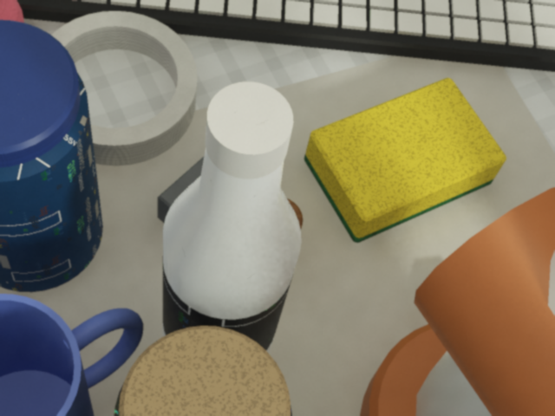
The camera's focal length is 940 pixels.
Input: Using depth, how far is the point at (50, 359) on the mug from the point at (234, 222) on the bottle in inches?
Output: 6.8 inches.
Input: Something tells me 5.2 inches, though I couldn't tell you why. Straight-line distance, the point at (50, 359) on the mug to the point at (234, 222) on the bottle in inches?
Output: 6.8 inches.
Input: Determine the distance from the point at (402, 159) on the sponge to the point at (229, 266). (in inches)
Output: 8.3 inches.
